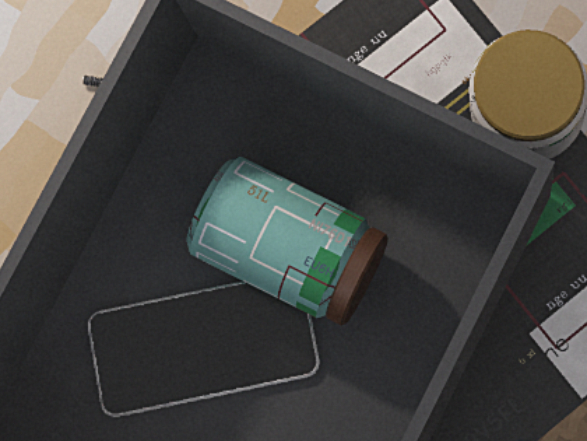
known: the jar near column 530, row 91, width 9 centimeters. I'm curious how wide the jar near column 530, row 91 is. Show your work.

Physical span = 9.0 cm (as stated)
Answer: 9.0 cm
